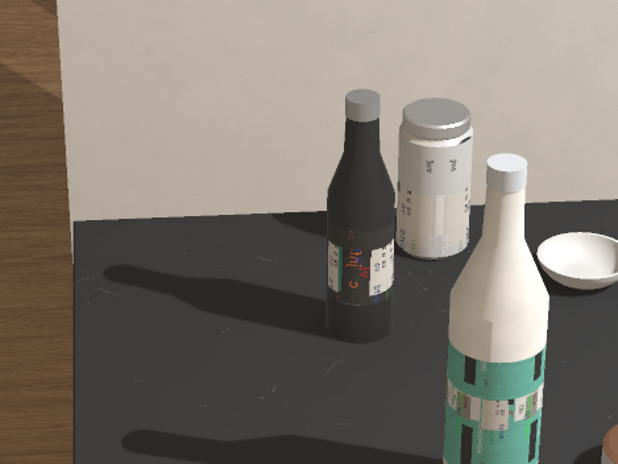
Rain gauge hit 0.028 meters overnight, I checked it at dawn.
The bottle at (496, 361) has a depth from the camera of 1.64 meters.
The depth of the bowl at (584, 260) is 2.07 meters.
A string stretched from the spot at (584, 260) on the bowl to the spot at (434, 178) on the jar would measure 0.17 meters.
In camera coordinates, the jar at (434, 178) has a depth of 2.03 meters.
